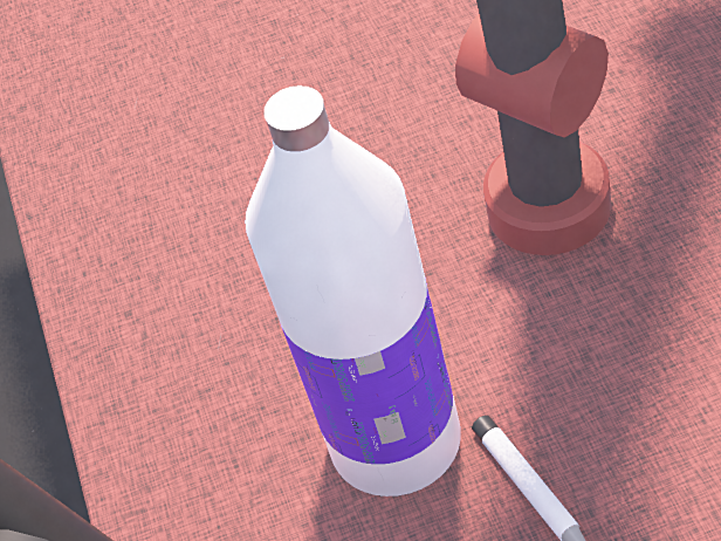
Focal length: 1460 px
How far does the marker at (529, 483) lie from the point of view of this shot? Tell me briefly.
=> Estimated at 911 millimeters.
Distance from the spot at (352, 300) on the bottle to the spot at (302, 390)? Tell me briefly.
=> ~236 millimeters
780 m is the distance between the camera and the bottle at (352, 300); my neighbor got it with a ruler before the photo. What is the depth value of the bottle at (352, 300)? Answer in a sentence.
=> 780 m can't be right. It looks like about 780 millimeters.
